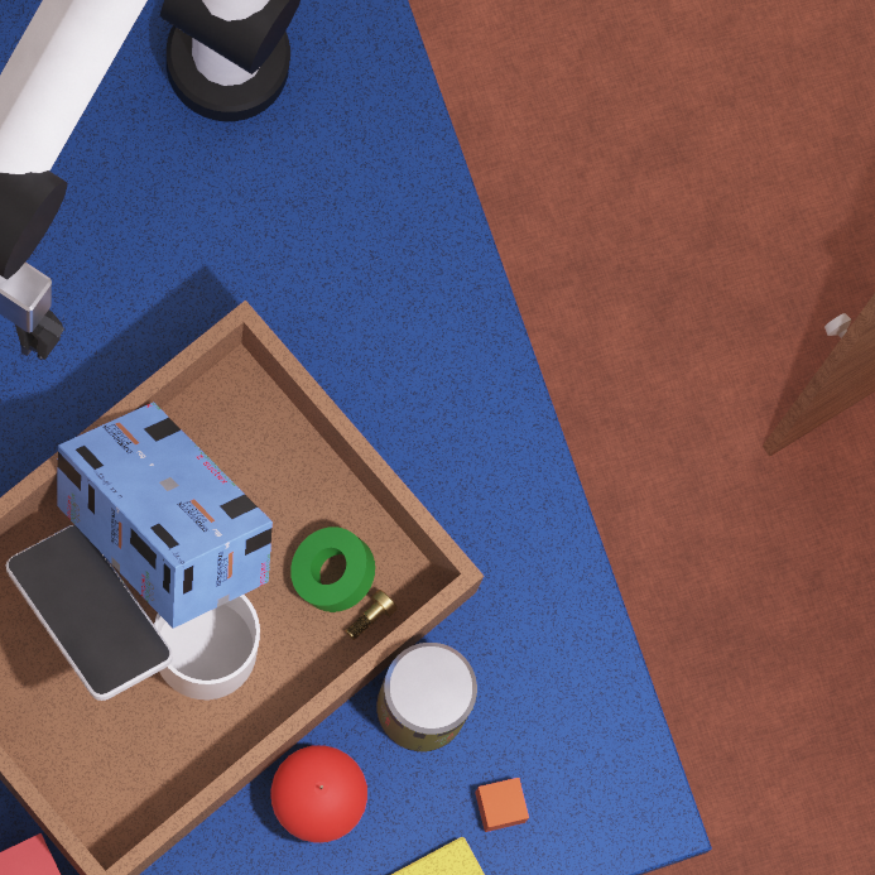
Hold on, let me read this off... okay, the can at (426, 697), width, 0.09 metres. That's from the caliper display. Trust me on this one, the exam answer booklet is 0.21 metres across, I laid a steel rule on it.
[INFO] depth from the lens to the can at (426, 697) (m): 3.74
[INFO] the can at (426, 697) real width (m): 0.09
